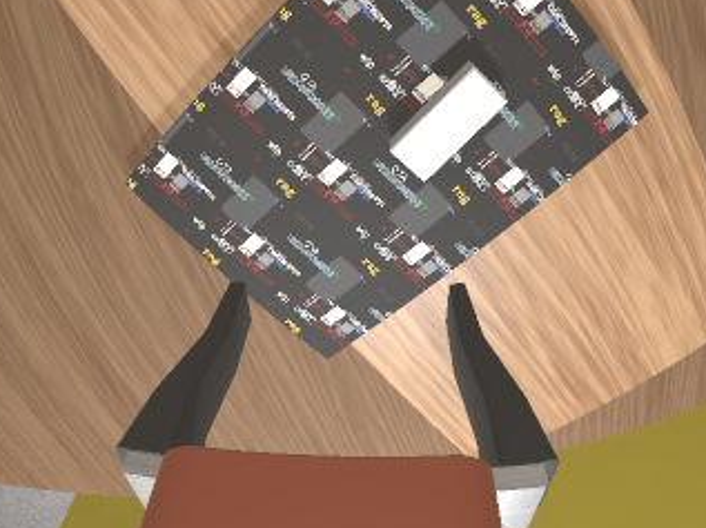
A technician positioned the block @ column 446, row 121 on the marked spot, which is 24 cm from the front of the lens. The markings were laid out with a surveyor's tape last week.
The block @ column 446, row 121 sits 24 cm from the camera.
